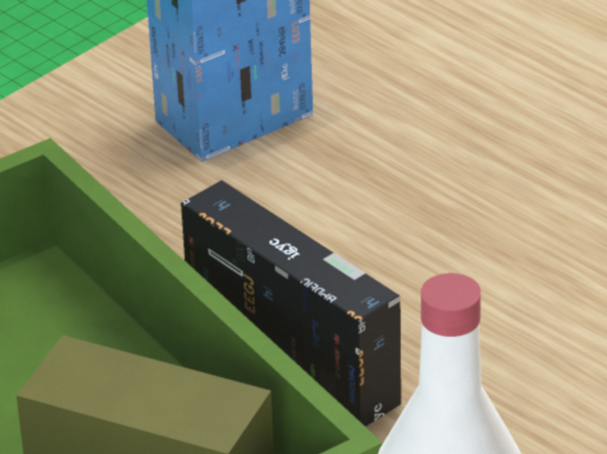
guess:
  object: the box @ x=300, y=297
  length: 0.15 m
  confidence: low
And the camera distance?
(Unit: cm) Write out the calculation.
Actual size ≈ 17.9 cm
Edge pixels: (199, 193), (400, 377)
Size in the image = √((400 − 199)² + (377 − 193)²) = 273 px
Focal length ≈ 2940 px
Depth = focal length × actual size / size in the image = 2940 × 17.9 / 273 = 192.8 cm
